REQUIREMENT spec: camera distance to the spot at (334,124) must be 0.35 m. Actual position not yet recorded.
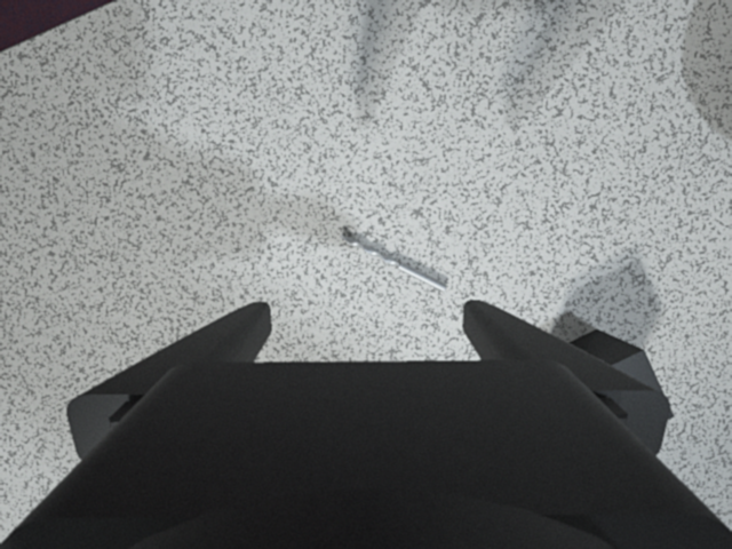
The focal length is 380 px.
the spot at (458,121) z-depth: 0.197 m
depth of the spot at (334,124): 0.197 m
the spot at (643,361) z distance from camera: 0.174 m
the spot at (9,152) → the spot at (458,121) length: 0.235 m
